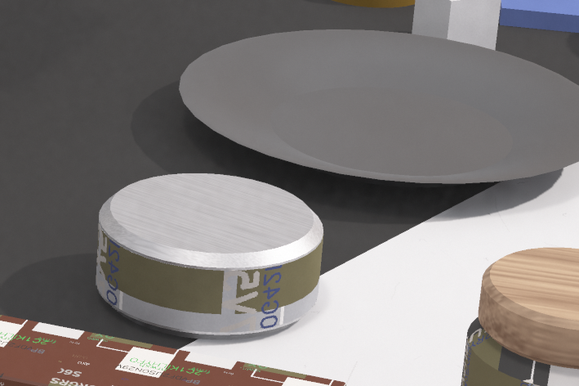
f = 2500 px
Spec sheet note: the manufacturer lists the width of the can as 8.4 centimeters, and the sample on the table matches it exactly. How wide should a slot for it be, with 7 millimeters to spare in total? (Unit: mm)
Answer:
91 millimeters
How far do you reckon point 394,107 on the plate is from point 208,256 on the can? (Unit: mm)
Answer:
269 millimeters
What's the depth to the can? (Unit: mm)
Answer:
915 millimeters
